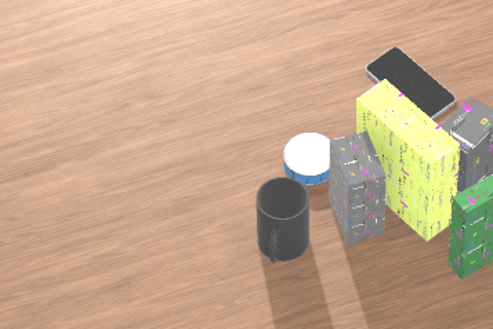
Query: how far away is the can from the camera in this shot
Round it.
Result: 15 feet
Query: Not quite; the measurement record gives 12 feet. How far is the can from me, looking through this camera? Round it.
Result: 12 feet
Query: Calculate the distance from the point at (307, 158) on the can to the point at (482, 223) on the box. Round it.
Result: 1 foot
